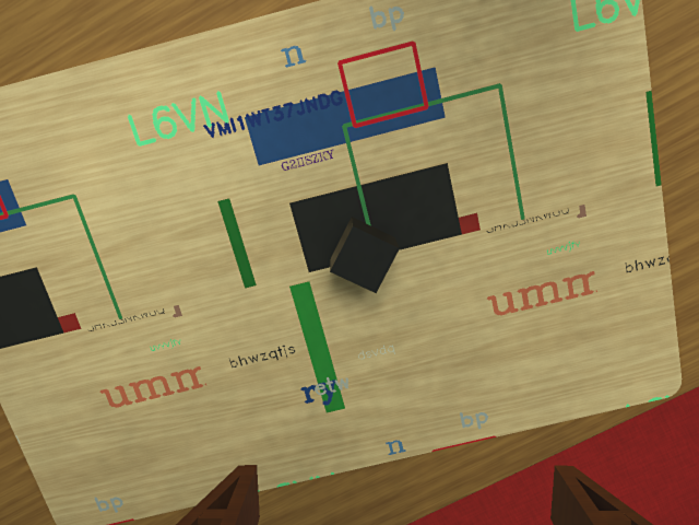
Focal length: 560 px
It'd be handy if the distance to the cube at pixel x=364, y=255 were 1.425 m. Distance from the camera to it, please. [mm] Along the camera's viewing axis, the cube at pixel x=364, y=255 is 356 mm out.
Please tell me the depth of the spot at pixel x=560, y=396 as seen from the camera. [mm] The spot at pixel x=560, y=396 sits 421 mm from the camera.
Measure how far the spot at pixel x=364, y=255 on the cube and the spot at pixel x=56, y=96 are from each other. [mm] The 3D distance between the spot at pixel x=364, y=255 on the cube and the spot at pixel x=56, y=96 comes to 222 mm.
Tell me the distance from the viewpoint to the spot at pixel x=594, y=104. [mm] The distance between the lens and the spot at pixel x=594, y=104 is 367 mm.
